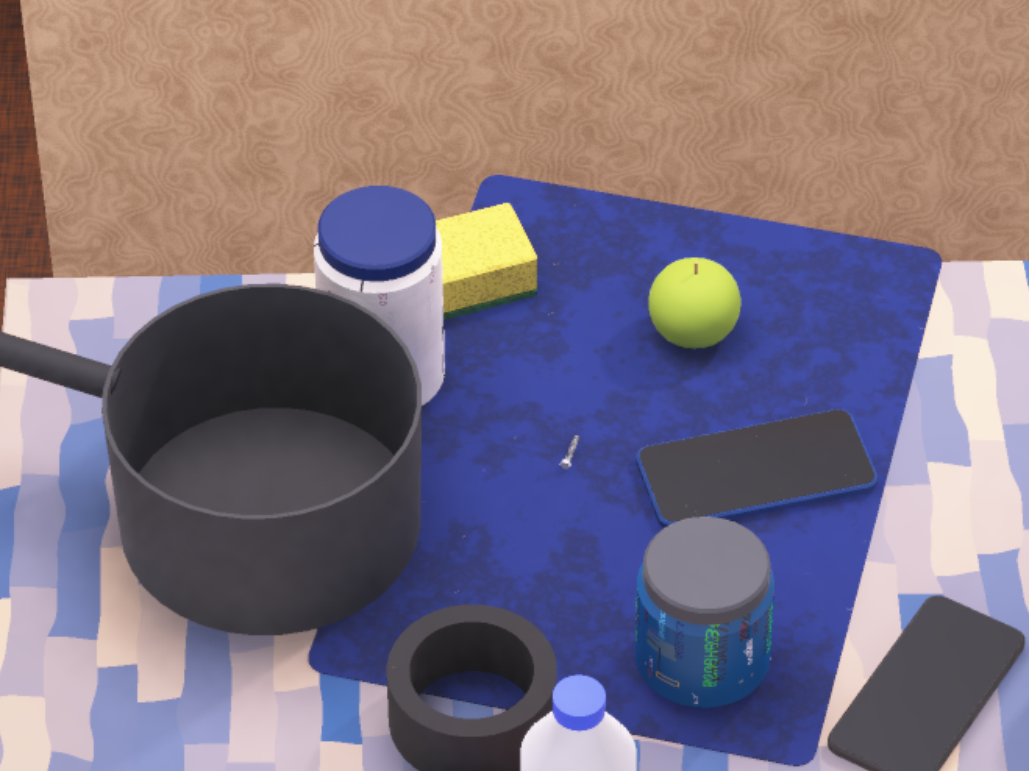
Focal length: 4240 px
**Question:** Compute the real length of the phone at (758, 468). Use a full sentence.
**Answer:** The longest visible dimension of the phone at (758, 468) is 15 cm.

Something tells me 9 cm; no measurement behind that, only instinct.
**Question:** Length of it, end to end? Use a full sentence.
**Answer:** The longest visible dimension of the phone at (758, 468) is 15 cm.

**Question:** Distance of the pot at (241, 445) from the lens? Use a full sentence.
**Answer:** The pot at (241, 445) sits 277 cm from the camera.

